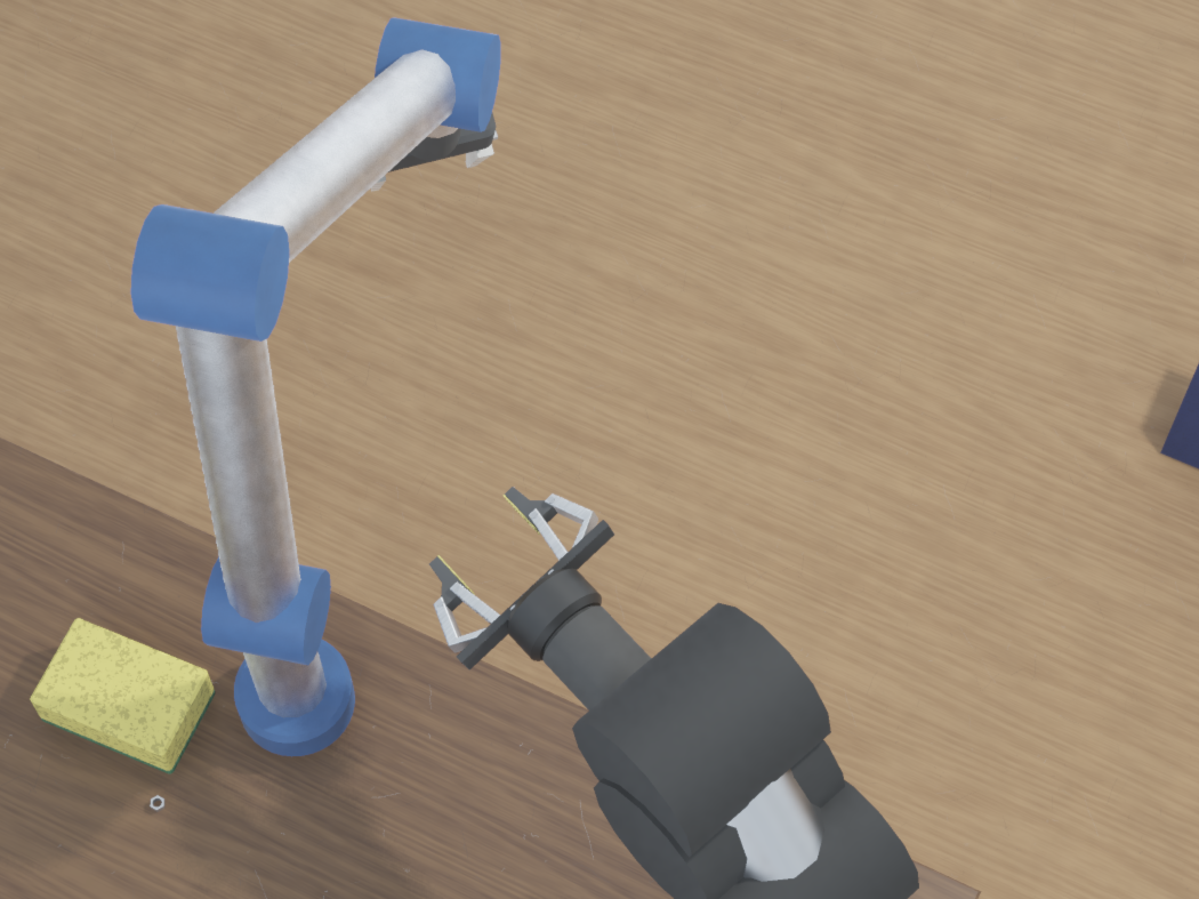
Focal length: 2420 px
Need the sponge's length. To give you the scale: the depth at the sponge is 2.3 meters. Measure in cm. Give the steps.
Distance: about 230.0 cm (as stated)
Edge pixels: (49, 664), (197, 726)
Size in the image = sqrt((197 - 49)^2 + (726 - 664)^2) = 160 px
Actual size = distance * size in the image / focal length = 230.0 * 160 / 2420 = 15.2 cm
